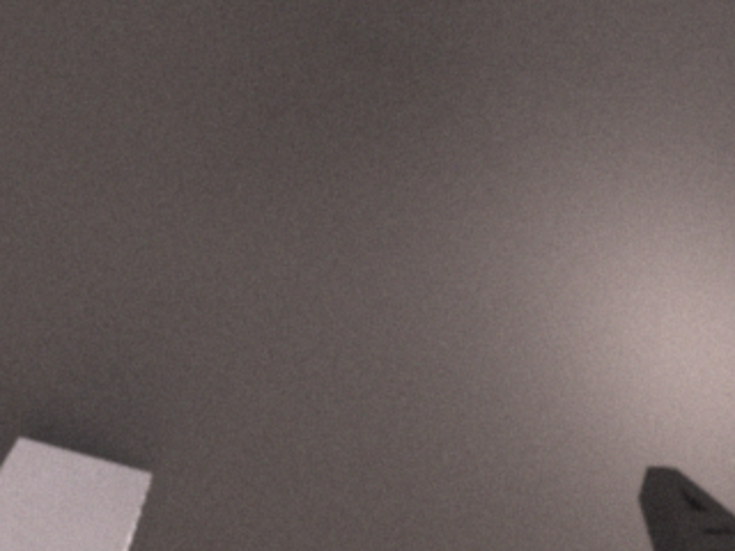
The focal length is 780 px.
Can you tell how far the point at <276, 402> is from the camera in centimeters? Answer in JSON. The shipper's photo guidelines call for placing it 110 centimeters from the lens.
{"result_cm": 20.2}

